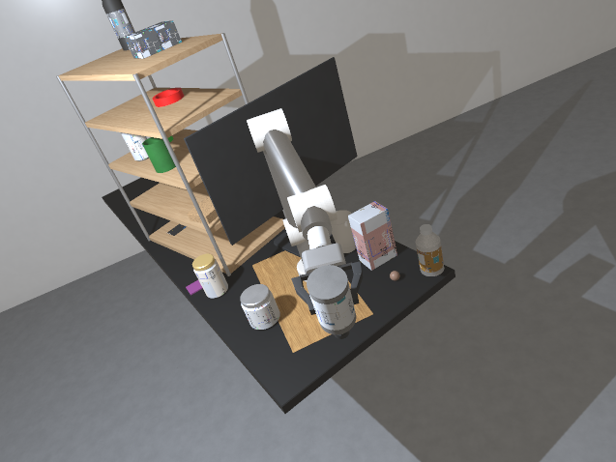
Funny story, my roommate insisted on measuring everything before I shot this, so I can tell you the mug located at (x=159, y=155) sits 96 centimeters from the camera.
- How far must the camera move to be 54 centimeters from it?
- 42 centimeters
